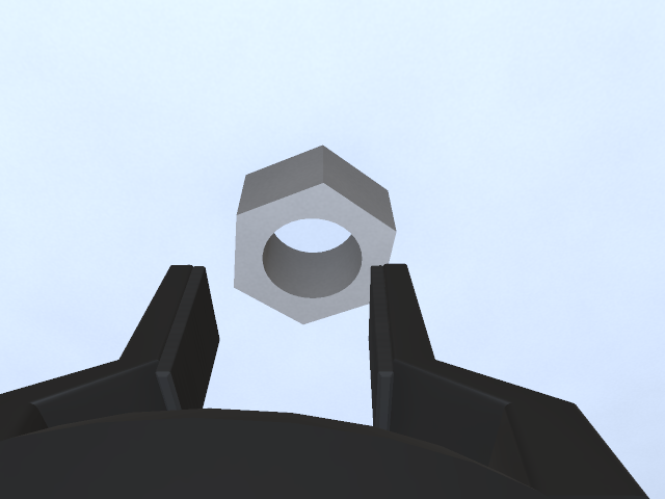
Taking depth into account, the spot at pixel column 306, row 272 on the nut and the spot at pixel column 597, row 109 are 7.2 cm apart.
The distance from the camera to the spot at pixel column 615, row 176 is 12.2 cm.
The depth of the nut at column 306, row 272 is 12.6 cm.
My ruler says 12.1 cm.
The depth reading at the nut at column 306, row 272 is 12.1 cm.
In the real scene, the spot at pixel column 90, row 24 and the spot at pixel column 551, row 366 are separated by 14 cm, point to point.
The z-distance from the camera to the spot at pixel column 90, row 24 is 9.7 cm.
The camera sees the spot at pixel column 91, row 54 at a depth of 10 cm.
